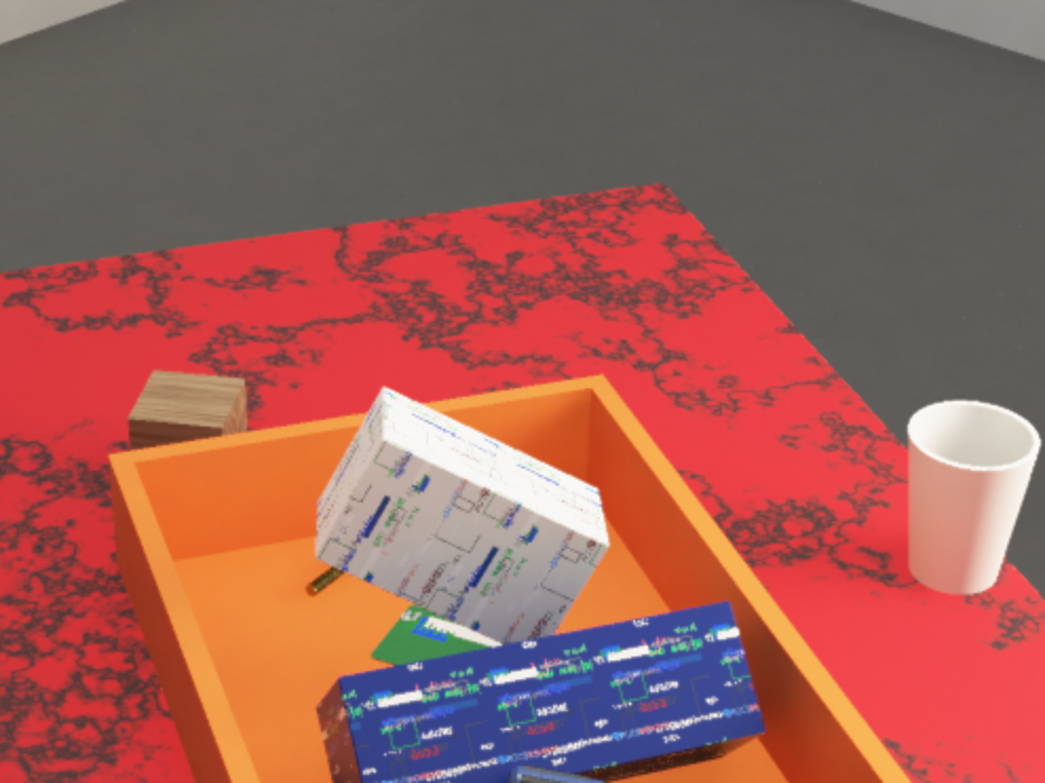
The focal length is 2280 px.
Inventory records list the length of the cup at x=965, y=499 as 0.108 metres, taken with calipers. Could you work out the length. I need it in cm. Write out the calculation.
Actual size = 10.8 cm (from the question)
So the length is 10.8 cm.
